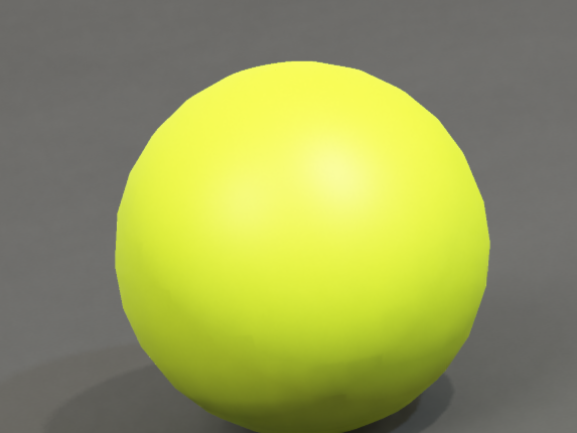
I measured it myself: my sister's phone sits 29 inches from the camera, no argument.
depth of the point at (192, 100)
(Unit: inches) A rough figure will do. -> 21 inches.
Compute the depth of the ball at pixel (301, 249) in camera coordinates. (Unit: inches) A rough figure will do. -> 20 inches.
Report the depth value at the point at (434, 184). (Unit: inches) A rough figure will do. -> 20 inches.
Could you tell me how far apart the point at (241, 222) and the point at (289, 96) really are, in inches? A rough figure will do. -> 1 inch.
